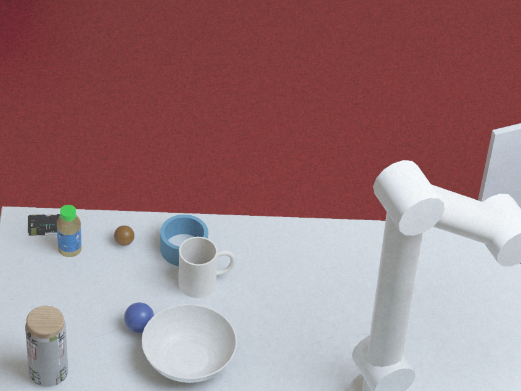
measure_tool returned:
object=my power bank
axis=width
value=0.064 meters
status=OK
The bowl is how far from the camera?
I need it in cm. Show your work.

Real span ≈ 17.1 cm
Edge pixels: (142, 343), (237, 343)
Span in the image = 237 - 142 = 95 px
Focal length ≈ 1740 px
Depth = focal length × real span / span in the image = 1740 × 17.1 / 95 = 313.2 cm
